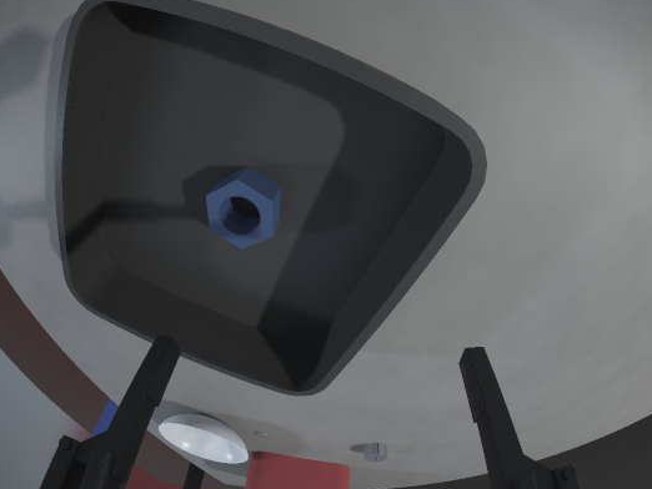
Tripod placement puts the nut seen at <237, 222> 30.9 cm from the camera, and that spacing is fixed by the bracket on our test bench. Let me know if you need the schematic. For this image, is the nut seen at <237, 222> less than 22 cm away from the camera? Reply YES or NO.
NO

